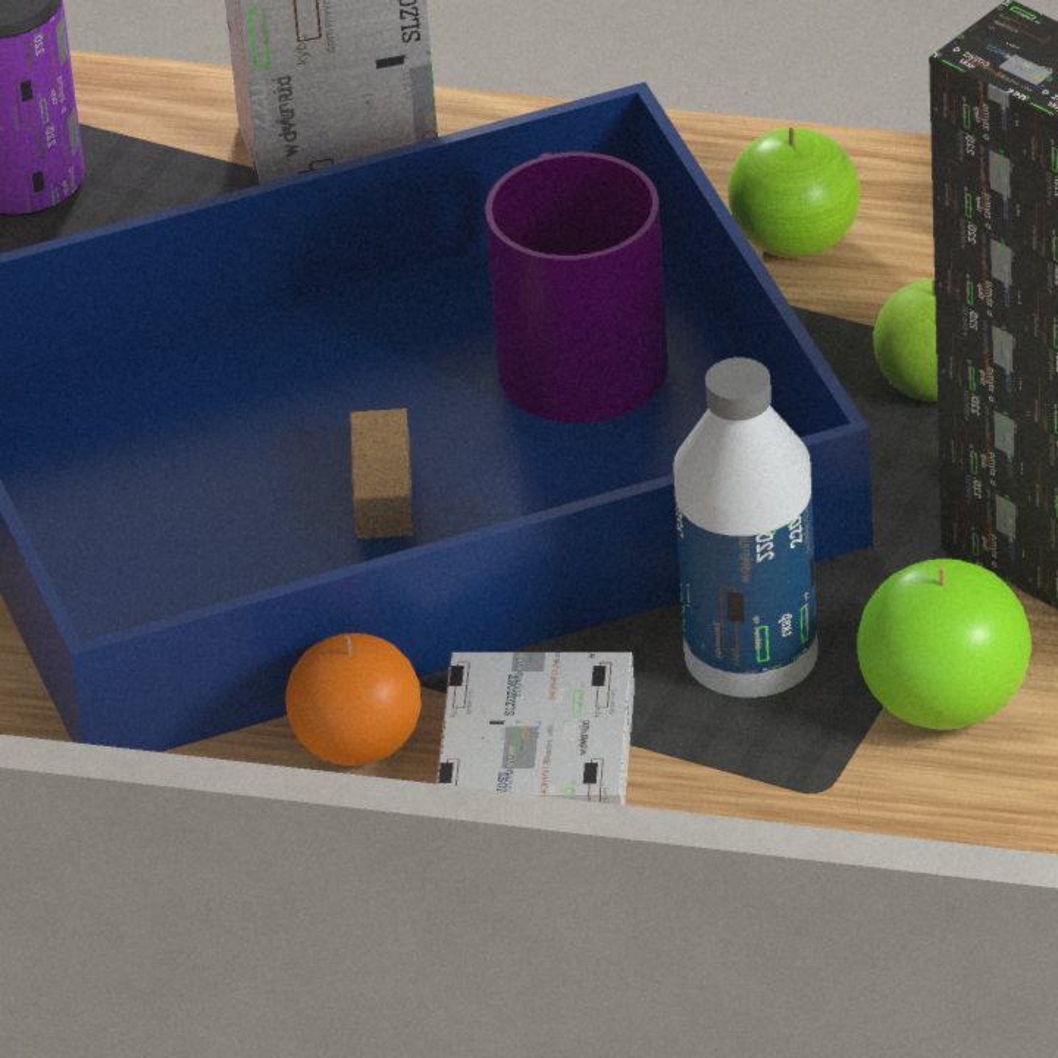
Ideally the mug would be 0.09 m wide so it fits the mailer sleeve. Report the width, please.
I'd put it at 0.08 m.

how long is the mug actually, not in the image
close to 0.13 m

